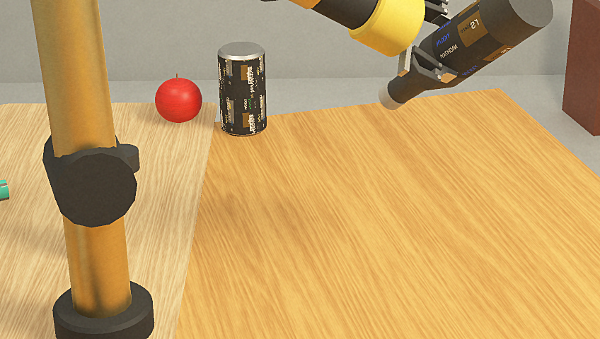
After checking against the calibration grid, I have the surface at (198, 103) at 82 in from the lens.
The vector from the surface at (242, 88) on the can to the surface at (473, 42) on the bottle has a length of 26 in.
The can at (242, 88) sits 79 in from the camera.
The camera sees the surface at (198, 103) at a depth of 82 in.
